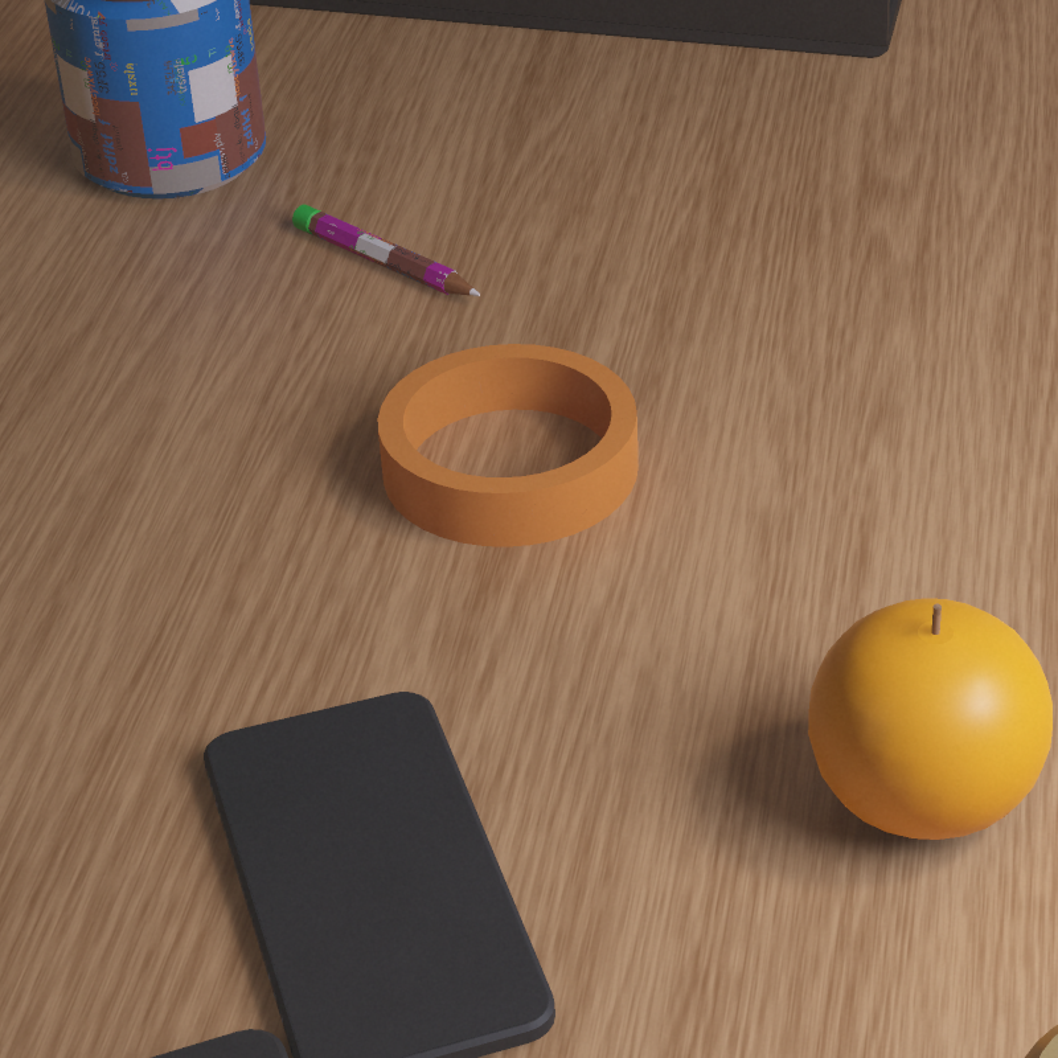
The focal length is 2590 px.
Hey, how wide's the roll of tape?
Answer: 9.2 centimetres
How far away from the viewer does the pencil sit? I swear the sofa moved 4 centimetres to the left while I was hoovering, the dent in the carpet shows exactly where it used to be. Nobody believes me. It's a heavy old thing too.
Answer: 106.6 centimetres
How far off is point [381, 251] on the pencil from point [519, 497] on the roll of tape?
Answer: 19.8 centimetres
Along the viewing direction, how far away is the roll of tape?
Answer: 91.4 centimetres
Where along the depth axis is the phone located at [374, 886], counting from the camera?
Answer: 78.2 centimetres
